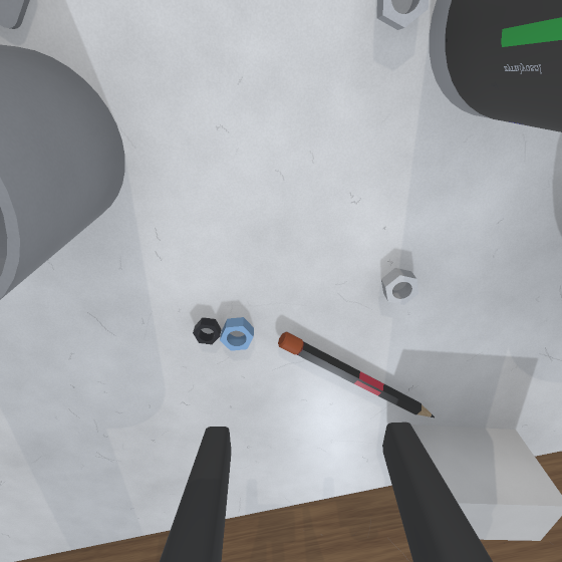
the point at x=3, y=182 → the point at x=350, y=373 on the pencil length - 18.3 centimetres
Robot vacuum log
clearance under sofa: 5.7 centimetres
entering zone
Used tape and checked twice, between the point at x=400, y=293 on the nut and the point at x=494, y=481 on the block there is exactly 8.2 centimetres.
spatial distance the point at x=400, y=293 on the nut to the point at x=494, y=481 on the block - 8.2 centimetres
